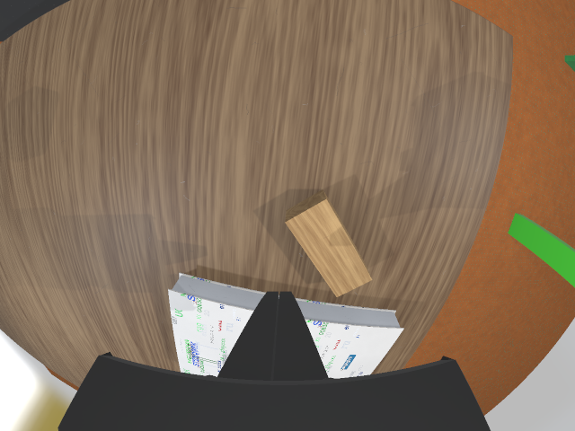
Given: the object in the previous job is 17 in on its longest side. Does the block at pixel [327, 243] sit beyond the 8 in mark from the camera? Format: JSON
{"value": false}
